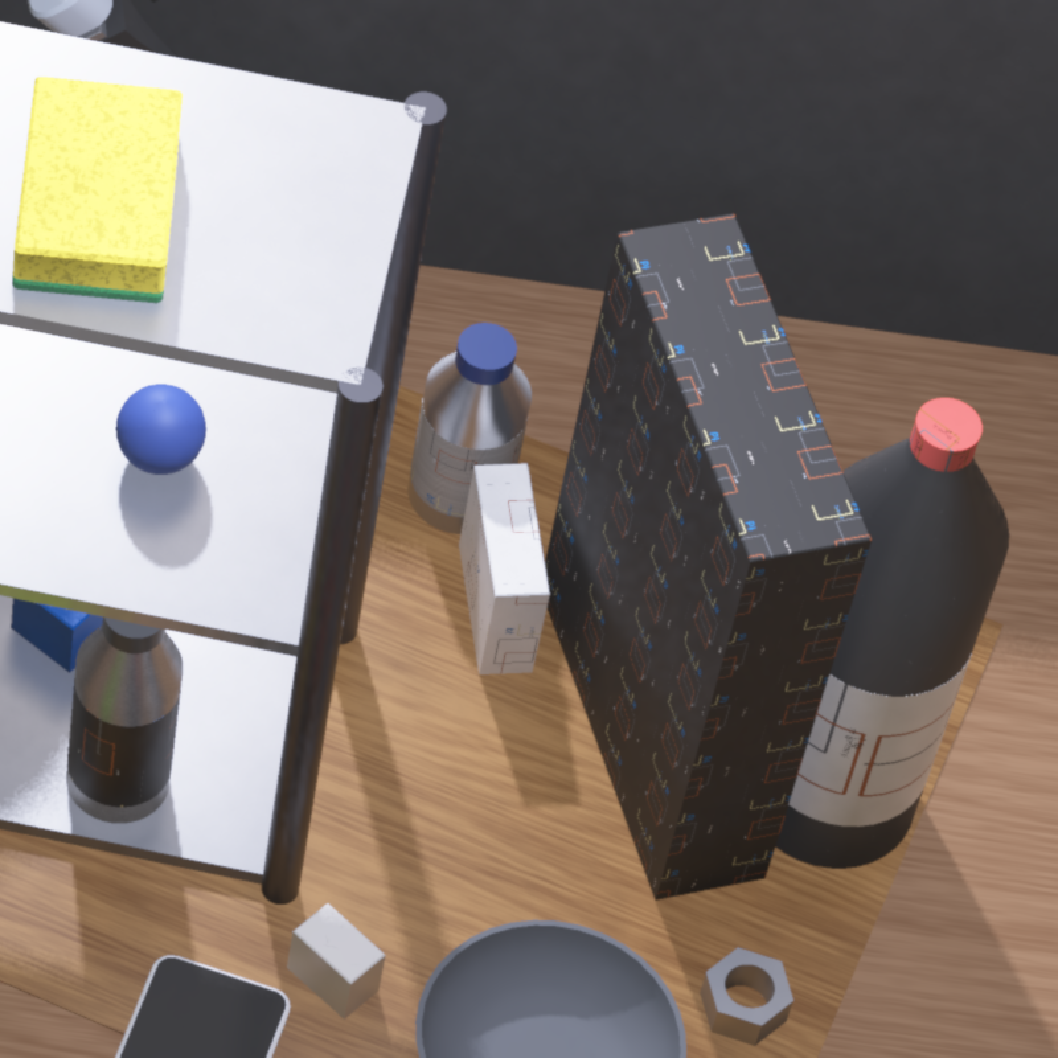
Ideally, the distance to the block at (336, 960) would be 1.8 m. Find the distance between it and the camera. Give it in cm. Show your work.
Physical size ≈ 5.0 cm
Endpoints: (298, 927), (374, 995)
Size in the image = √((374 - 298)² + (995 - 927)²) = 102 px
Focal length ≈ 4800 px
Depth = focal length · physical size / size in the image = 4800 · 5.0 / 102 = 235.3 cm
